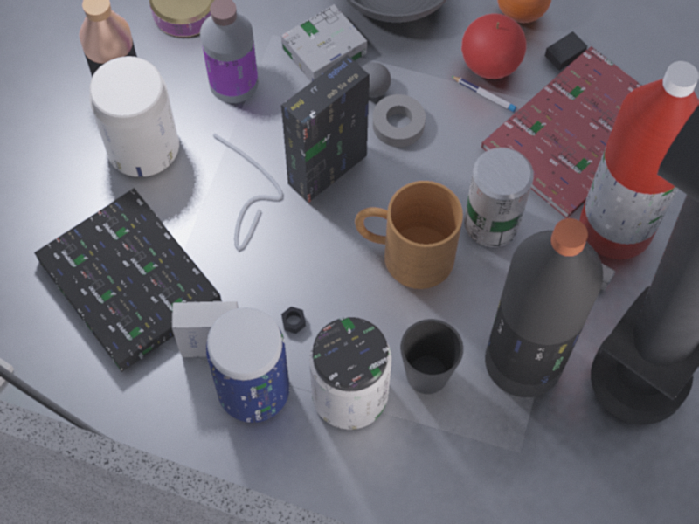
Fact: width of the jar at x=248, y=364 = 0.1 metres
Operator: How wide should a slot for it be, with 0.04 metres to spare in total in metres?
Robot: 0.14 metres
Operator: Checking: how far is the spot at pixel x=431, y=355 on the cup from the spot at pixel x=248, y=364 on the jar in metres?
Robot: 0.32 metres
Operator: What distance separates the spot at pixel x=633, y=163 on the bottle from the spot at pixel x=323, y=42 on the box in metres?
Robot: 0.61 metres
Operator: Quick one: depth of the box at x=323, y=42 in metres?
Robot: 2.01 metres
